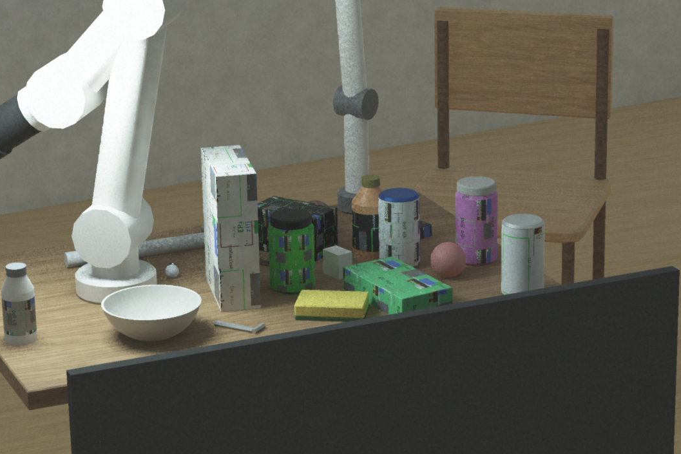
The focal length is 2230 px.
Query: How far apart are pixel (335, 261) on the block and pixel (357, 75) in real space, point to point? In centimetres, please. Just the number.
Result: 40
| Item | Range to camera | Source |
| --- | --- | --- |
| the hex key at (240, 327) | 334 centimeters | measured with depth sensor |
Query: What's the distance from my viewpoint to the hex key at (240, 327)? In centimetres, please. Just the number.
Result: 334
